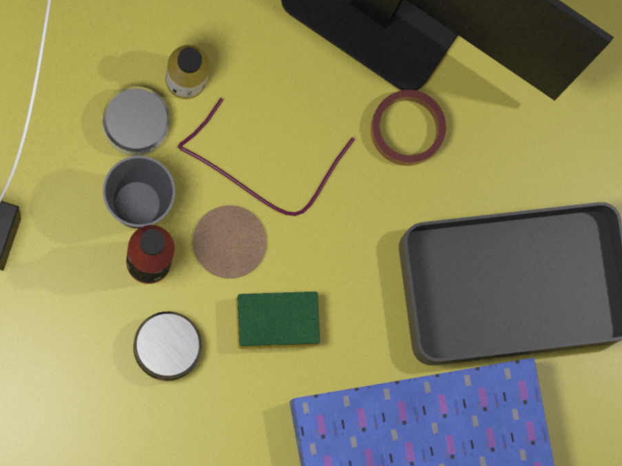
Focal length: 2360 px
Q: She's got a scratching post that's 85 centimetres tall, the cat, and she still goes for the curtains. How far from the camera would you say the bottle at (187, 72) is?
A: The distance from the camera to the bottle at (187, 72) is 291 centimetres.
